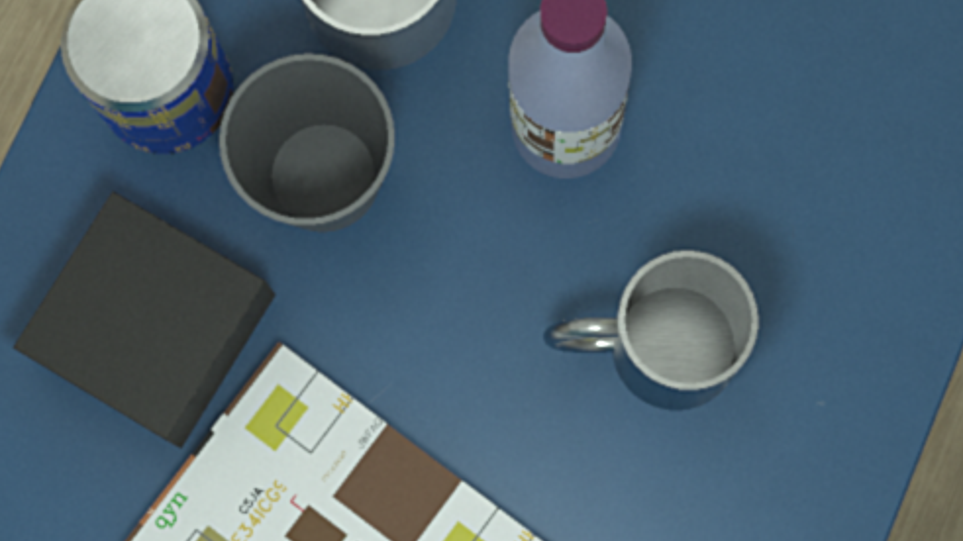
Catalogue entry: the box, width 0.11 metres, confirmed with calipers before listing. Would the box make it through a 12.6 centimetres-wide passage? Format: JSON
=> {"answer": true}
